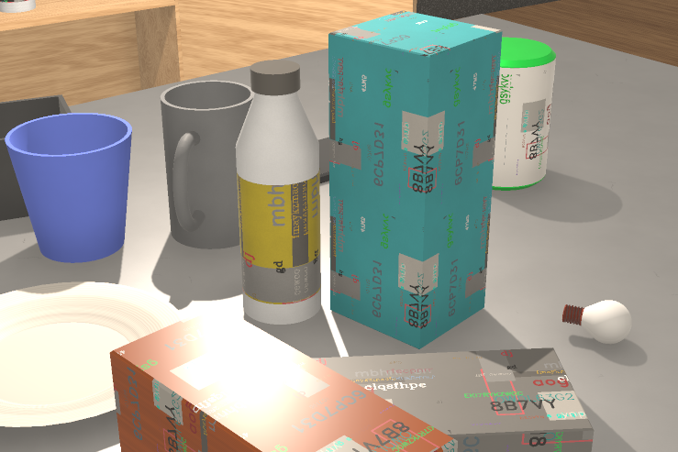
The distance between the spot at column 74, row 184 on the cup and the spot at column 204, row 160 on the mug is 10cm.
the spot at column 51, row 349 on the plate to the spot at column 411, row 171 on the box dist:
27cm
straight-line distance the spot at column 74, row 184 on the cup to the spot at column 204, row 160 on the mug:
10cm
